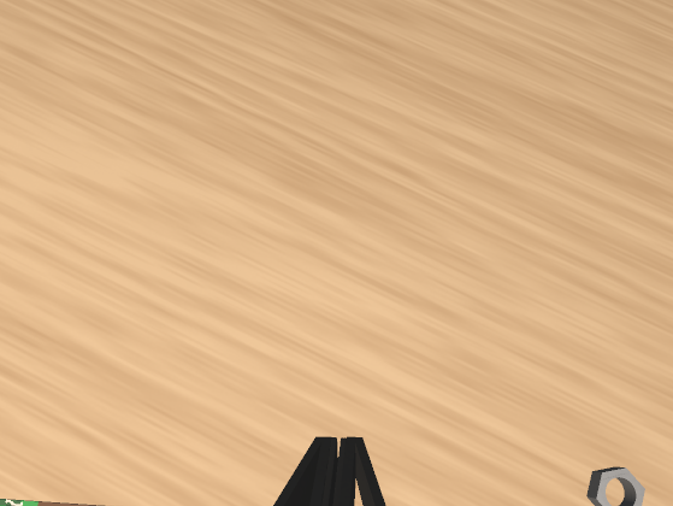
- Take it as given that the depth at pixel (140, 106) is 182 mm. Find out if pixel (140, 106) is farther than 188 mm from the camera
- no
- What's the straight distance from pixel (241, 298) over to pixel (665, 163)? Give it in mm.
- approx. 143 mm
